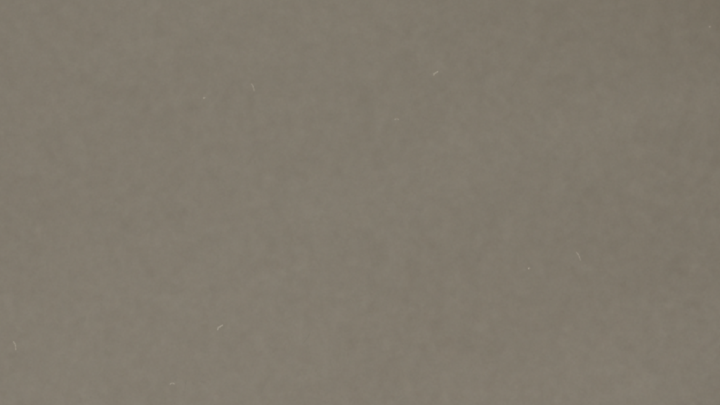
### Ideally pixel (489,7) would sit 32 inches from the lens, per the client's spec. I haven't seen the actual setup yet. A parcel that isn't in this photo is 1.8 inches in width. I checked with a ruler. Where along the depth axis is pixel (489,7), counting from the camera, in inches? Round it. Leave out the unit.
35

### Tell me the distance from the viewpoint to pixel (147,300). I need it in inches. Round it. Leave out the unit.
31

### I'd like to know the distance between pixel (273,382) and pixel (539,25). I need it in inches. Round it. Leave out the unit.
8

